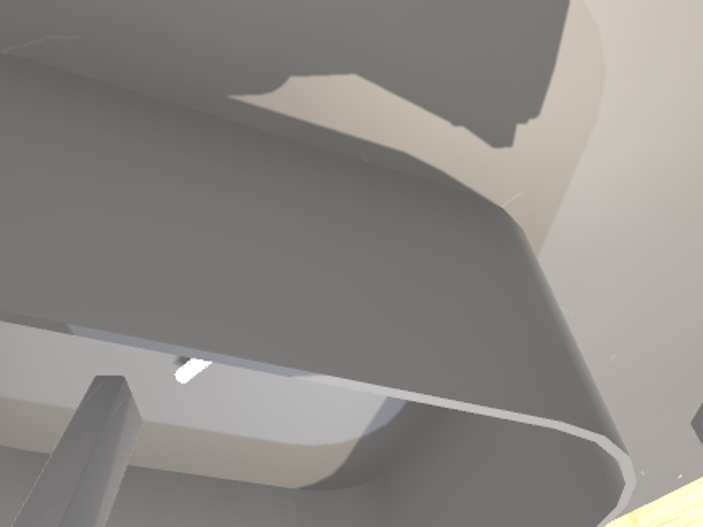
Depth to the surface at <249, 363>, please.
9.2 cm

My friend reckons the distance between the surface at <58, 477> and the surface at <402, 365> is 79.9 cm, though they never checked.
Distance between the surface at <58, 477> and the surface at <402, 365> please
5.9 cm

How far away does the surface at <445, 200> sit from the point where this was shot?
15.8 cm

